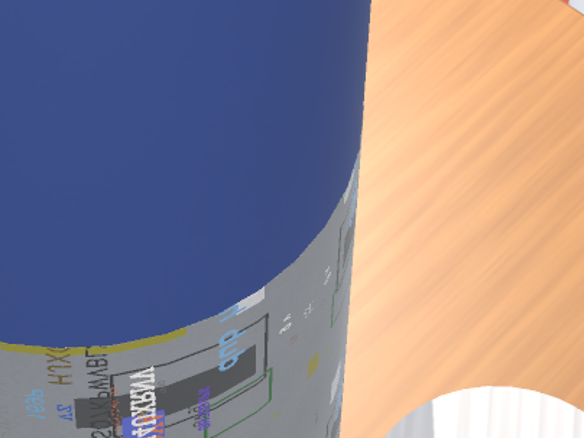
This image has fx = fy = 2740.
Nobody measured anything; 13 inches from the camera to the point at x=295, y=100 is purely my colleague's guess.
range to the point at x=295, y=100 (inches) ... 14.5
